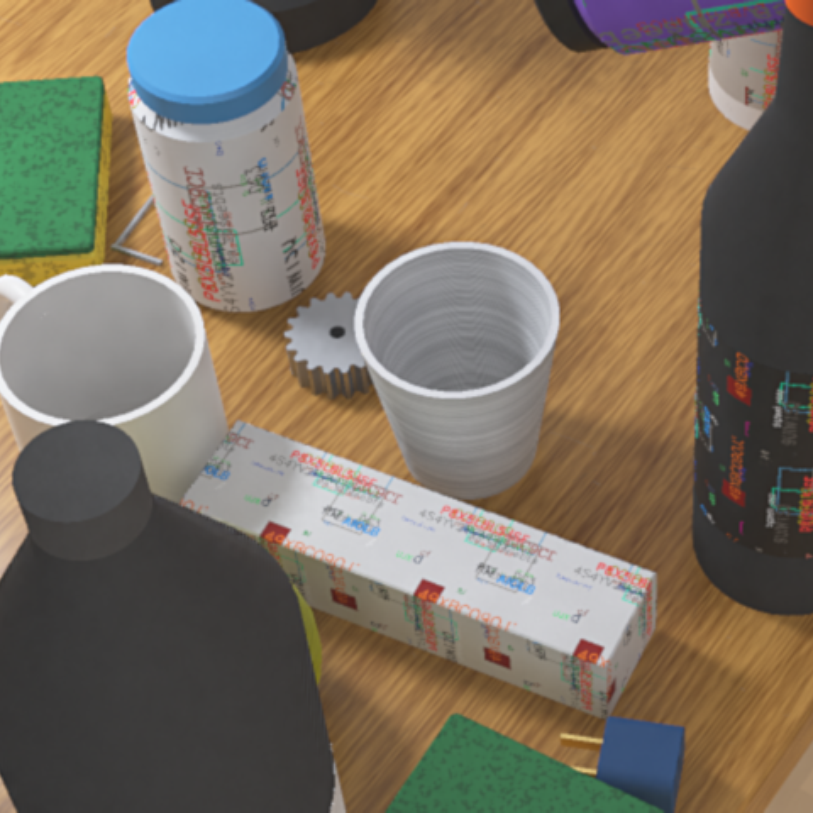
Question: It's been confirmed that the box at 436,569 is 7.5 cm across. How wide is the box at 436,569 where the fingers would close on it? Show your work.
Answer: True span ≈ 7.5 cm (given)
Answer: 7.5 cm
